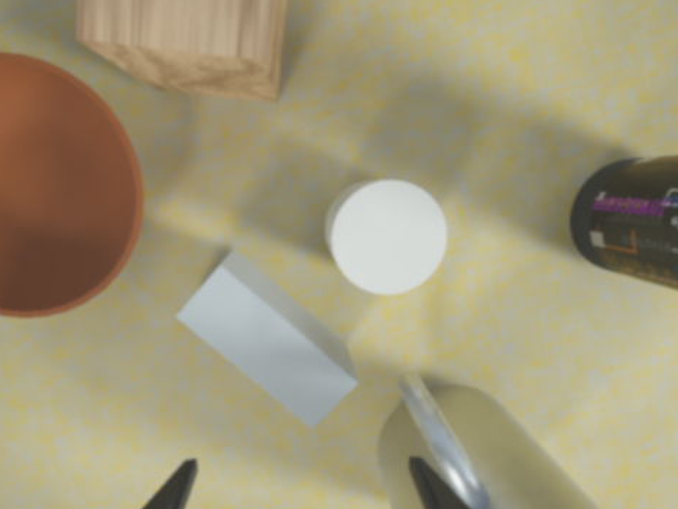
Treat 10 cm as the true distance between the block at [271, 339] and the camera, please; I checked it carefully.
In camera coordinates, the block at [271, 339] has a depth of 10 cm.
